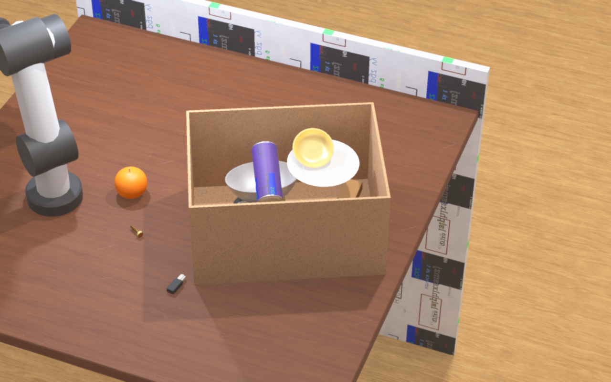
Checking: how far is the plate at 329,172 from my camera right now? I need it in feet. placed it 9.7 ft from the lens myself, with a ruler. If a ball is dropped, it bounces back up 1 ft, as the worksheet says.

No need to estimate: it's 9.7 ft.

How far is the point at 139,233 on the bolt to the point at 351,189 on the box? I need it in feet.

1.5 ft

